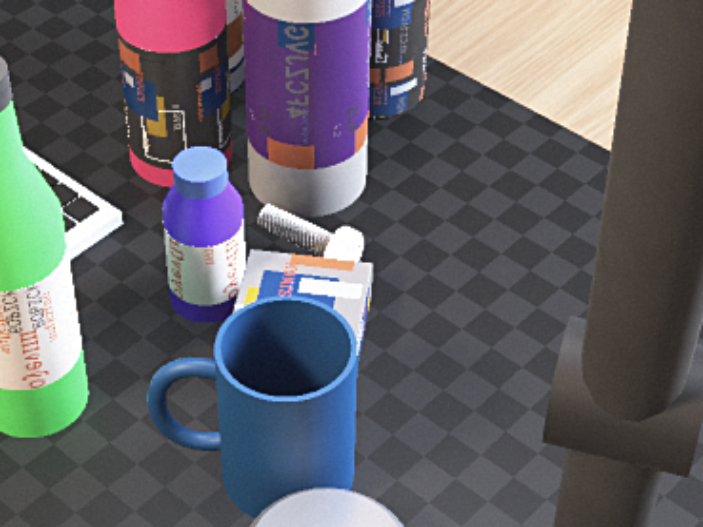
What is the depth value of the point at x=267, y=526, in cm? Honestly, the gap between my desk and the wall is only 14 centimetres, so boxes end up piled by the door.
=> 77.5 centimetres
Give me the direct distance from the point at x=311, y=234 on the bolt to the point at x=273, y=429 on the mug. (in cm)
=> 20.6 centimetres
